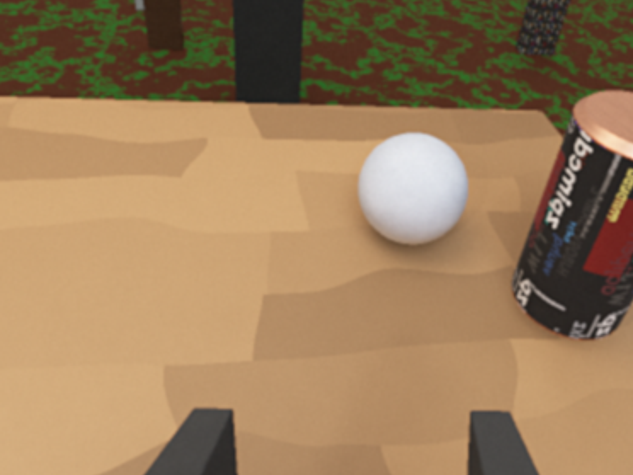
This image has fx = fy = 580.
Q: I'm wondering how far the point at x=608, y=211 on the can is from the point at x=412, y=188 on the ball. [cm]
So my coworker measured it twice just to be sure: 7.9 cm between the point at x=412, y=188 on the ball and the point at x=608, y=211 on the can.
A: 7.9 cm.
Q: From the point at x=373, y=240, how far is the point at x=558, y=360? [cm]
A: Approx. 9.8 cm.
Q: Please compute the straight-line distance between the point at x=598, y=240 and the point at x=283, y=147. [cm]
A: Approx. 18.5 cm.
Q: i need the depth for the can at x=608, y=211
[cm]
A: Approx. 18.8 cm.
